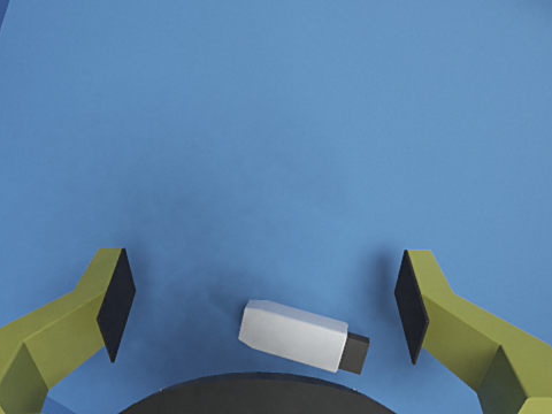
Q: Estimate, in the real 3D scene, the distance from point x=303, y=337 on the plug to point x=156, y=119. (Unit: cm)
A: 9.4
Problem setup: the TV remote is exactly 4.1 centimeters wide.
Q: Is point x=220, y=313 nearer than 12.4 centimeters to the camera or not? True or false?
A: False
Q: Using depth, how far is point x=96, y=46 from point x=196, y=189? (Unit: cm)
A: 6.1
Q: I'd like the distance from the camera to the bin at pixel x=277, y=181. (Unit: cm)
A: 16.8
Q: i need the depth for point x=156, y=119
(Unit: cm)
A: 17.1
